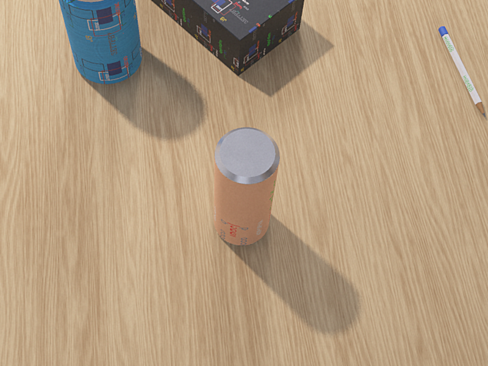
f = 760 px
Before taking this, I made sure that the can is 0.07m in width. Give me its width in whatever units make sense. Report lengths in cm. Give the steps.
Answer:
True span ≈ 7.0 cm (as stated)
So the width is 7.0 cm.
